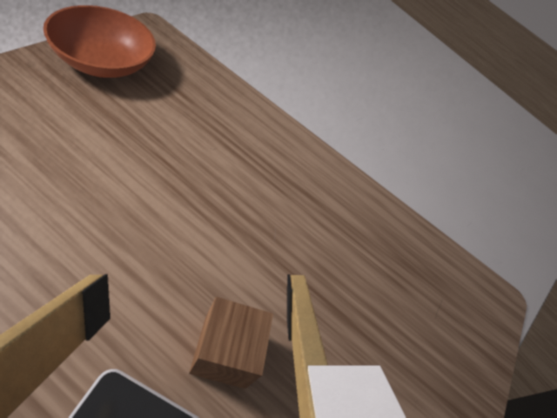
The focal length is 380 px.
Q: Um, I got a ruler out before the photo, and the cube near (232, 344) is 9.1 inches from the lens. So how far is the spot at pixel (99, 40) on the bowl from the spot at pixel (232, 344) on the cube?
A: A string stretched from the spot at pixel (99, 40) on the bowl to the spot at pixel (232, 344) on the cube would measure 13.6 inches.
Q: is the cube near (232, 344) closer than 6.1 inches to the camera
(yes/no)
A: no
